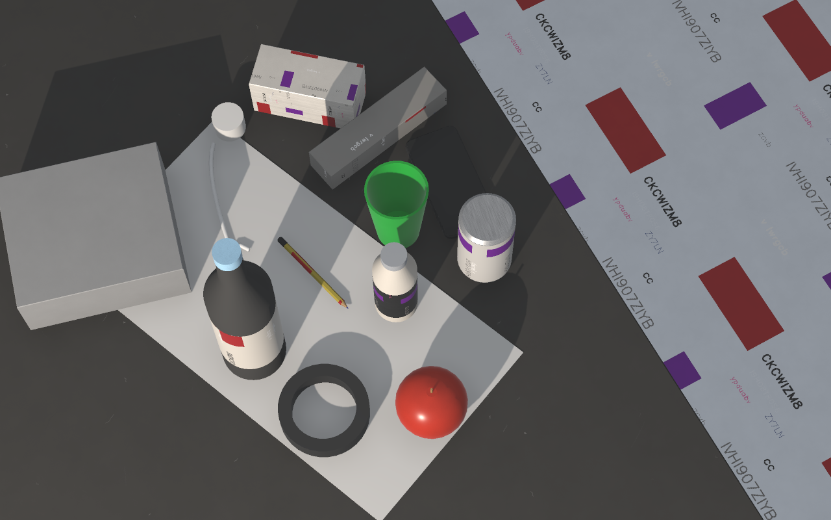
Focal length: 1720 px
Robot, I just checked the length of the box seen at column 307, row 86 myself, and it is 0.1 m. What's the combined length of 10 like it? It works out to 1 m.
